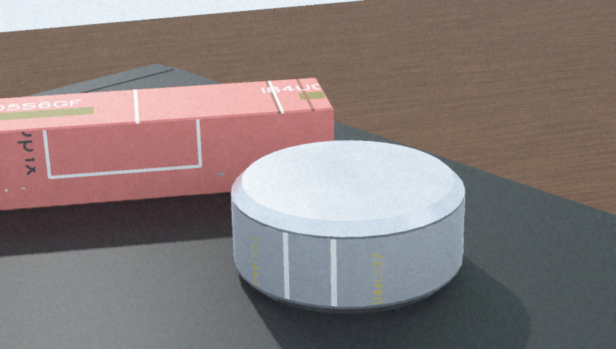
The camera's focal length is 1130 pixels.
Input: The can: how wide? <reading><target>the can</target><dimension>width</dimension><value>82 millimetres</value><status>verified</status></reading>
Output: 82 millimetres
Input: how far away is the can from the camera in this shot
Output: 375 millimetres
